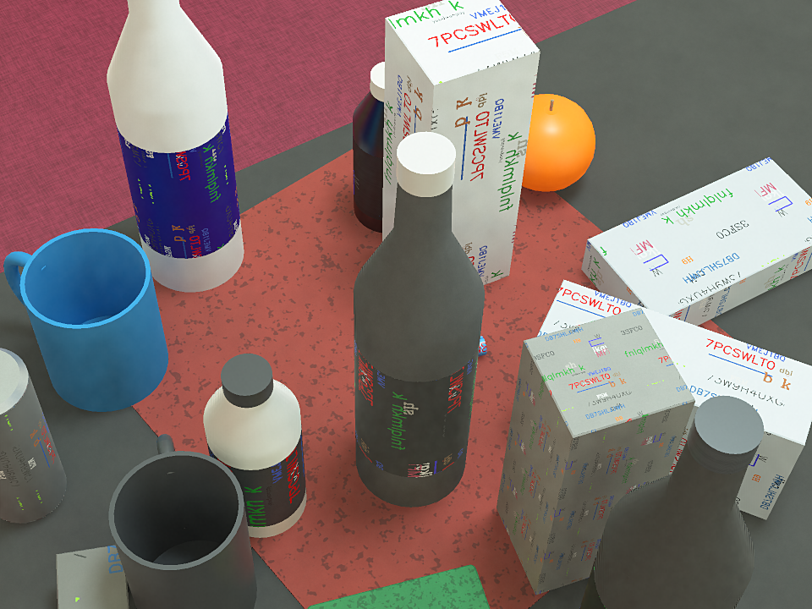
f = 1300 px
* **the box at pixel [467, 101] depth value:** 82.1 cm
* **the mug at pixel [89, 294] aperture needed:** 8.3 cm
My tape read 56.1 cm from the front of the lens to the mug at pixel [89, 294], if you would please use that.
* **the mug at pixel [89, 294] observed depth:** 56.1 cm
